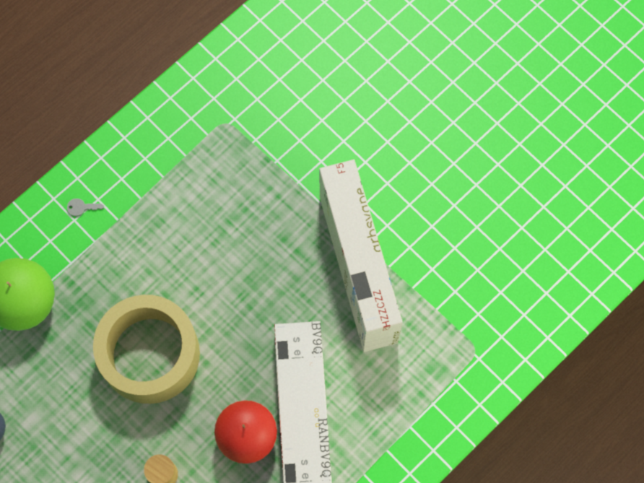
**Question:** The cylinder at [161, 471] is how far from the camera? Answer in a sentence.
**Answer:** The camera depth at the cylinder at [161, 471] is 1.31 m.

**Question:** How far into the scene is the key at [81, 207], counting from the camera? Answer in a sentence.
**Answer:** The key at [81, 207] is at a depth of 1.43 m.

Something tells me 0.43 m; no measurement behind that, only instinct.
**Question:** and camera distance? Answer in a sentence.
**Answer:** The camera sees the key at [81, 207] at a depth of 1.43 m.

